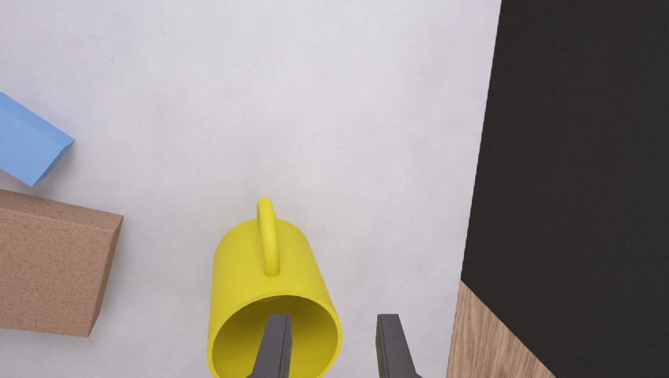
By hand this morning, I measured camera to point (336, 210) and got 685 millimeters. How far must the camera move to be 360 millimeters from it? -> 325 millimeters
